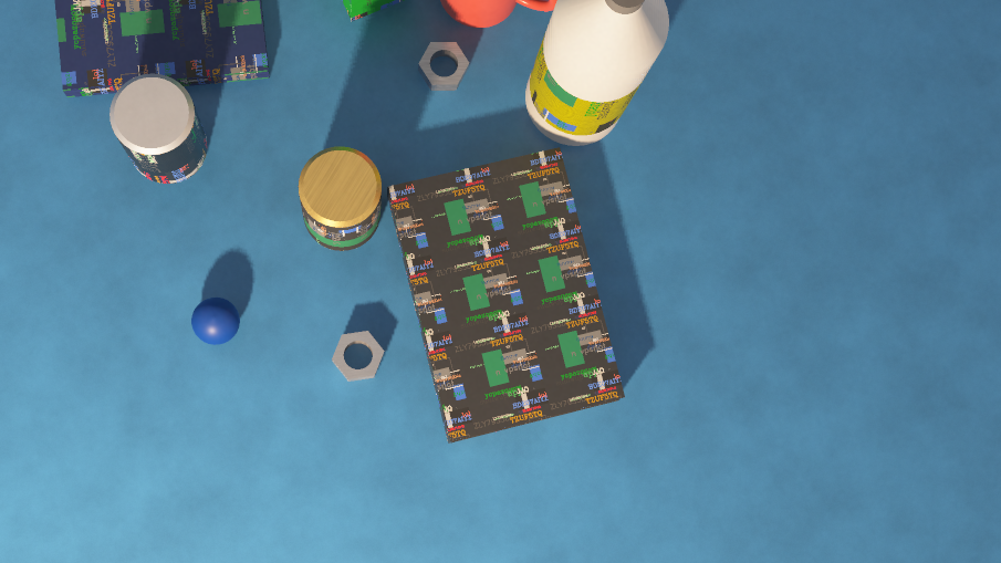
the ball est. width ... 0.04 metres
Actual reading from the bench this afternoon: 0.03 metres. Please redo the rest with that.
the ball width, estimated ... 0.03 metres
